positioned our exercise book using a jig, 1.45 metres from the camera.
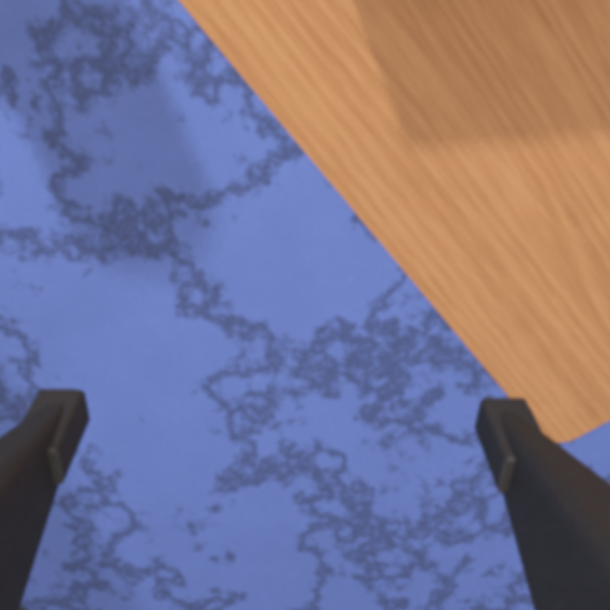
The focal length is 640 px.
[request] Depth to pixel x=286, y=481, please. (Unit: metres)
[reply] About 0.42 metres.
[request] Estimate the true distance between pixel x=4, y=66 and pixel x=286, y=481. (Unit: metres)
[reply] About 0.29 metres, straight-line.
